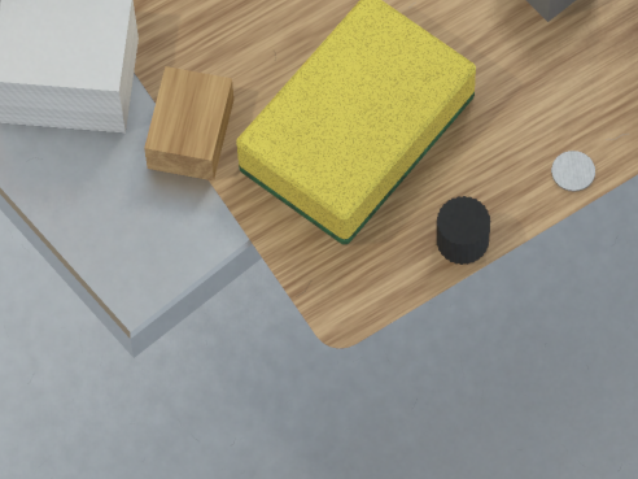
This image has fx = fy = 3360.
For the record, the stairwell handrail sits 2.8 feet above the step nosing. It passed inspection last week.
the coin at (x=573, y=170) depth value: 5.6 feet
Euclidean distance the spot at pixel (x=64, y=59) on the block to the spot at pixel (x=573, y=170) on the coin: 0.9 feet
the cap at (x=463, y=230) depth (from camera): 5.5 feet
